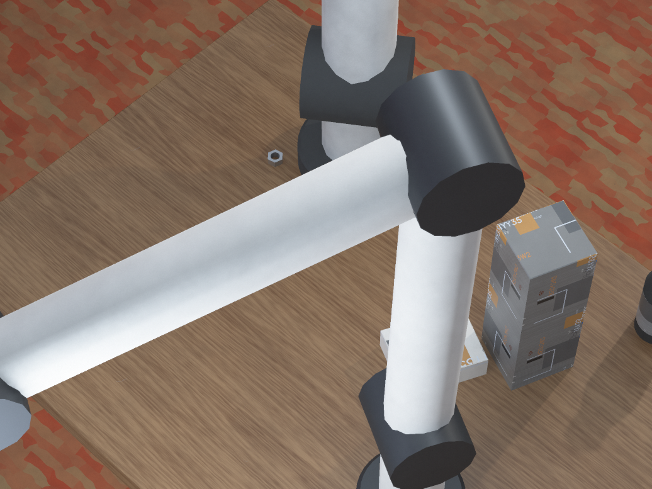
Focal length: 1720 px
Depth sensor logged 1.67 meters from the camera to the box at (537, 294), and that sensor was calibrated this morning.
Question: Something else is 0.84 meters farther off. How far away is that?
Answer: 2.51 meters

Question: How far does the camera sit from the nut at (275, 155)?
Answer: Approximately 1.99 meters

